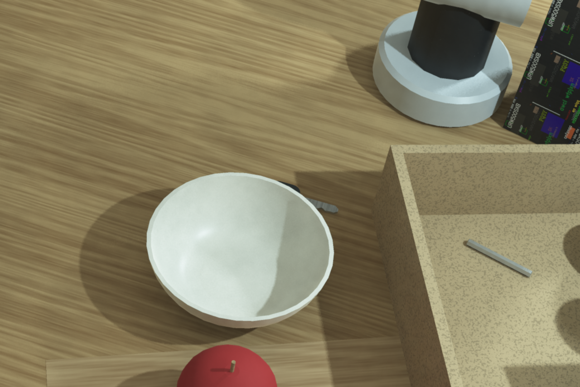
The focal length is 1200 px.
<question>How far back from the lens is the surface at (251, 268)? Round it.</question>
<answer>~87 centimetres</answer>
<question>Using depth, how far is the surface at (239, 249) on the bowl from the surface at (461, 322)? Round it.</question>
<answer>~17 centimetres</answer>
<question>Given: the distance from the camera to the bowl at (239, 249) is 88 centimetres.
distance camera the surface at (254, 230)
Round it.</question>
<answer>~89 centimetres</answer>
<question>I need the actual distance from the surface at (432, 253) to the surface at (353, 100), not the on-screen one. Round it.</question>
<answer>~17 centimetres</answer>
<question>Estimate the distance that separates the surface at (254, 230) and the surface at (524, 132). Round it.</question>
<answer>~26 centimetres</answer>
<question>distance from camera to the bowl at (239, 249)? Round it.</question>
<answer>88 centimetres</answer>
